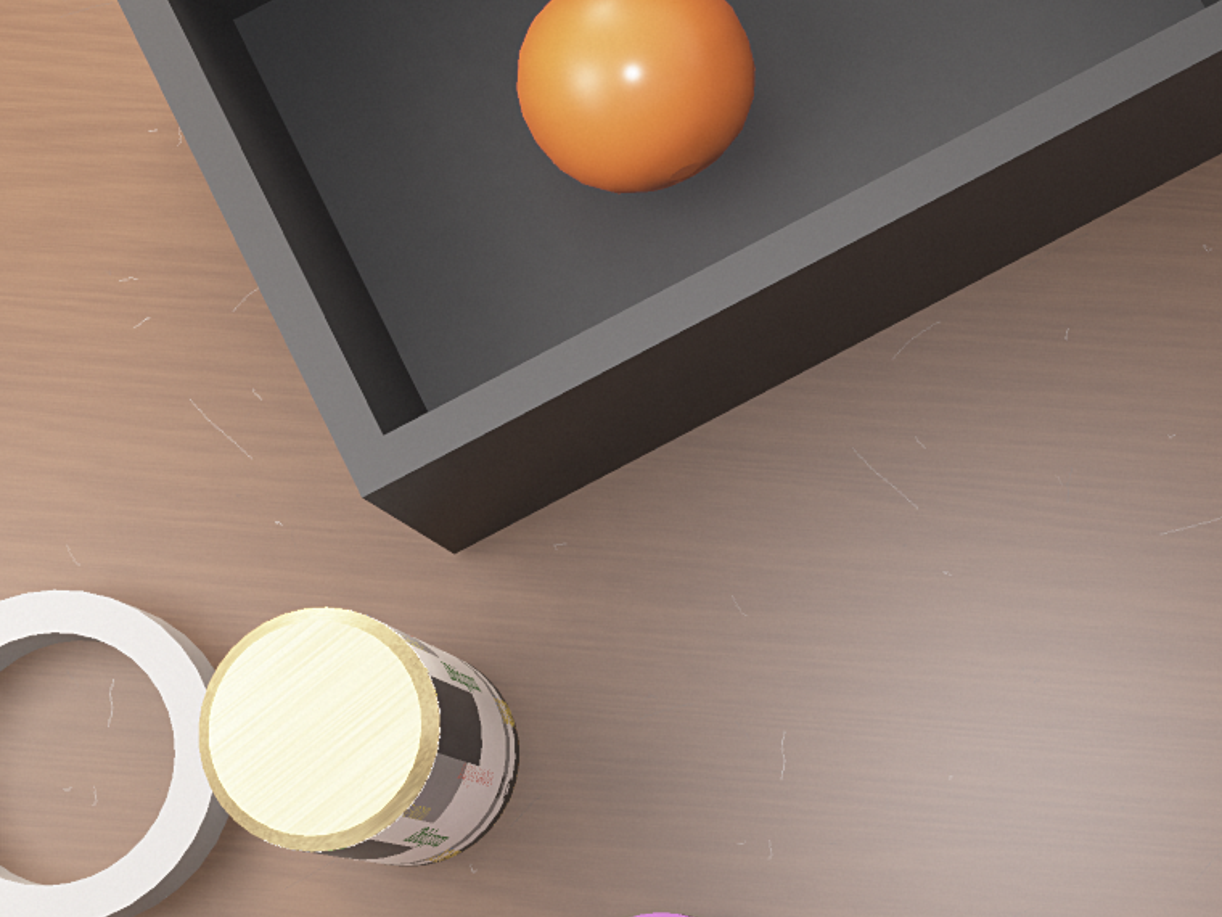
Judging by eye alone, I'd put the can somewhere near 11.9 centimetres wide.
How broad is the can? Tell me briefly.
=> I'd put it at 6.3 centimetres.
